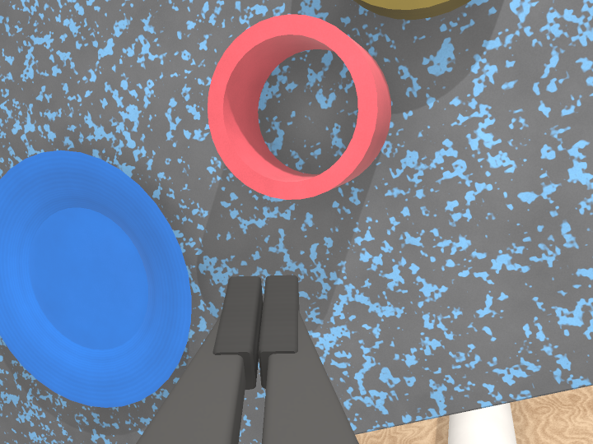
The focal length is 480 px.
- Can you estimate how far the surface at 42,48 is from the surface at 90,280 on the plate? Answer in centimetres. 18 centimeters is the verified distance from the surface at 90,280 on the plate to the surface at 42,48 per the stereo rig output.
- It comes to 18 centimeters.
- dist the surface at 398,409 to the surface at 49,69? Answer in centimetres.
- It comes to 35.2 centimeters.
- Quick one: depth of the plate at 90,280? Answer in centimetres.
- Depth: 37.7 centimeters.
